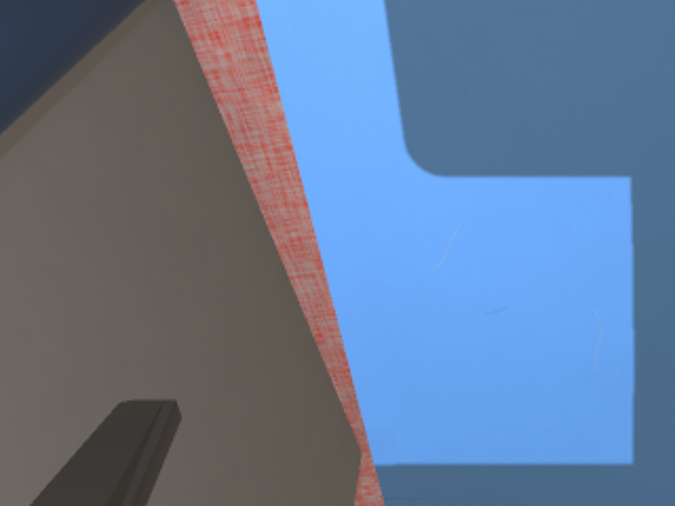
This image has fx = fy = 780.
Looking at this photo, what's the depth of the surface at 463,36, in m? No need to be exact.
0.13 m.
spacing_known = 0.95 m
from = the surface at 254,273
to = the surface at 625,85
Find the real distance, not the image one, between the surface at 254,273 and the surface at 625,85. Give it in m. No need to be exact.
0.95 m.
